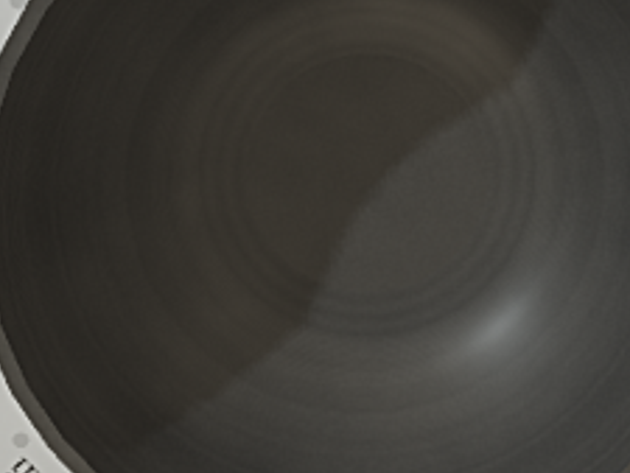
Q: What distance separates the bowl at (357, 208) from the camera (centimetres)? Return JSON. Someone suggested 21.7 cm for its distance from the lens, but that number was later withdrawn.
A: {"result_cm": 21.2}
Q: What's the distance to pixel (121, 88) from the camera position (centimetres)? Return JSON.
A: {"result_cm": 19.1}
